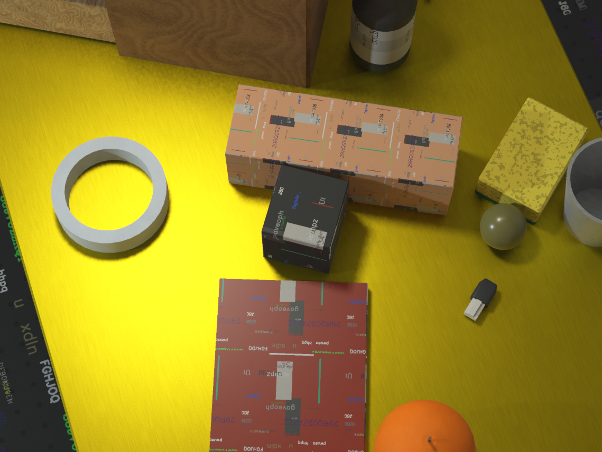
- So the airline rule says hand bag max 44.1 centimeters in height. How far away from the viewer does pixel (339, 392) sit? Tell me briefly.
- Roughly 109.4 centimeters from the viewpoint.
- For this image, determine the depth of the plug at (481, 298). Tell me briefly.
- It's roughly 112.1 centimeters from the lens.
